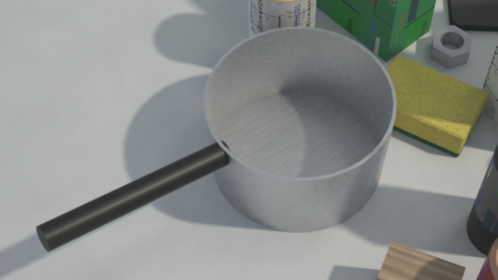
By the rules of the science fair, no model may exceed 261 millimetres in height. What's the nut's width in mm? 40
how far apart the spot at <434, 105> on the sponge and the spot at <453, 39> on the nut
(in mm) 115
